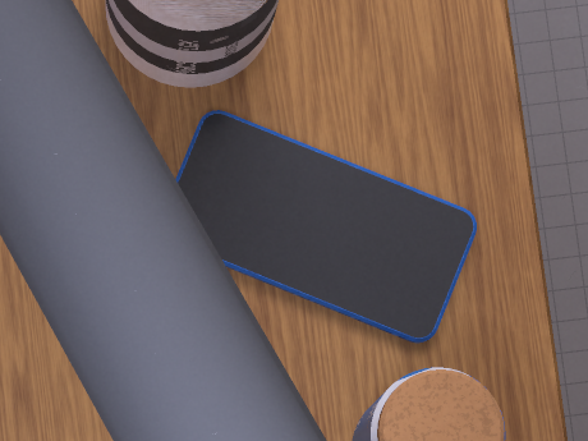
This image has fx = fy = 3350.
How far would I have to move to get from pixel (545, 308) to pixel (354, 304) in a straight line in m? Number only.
0.1
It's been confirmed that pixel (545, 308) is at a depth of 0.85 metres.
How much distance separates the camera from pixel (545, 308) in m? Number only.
0.85
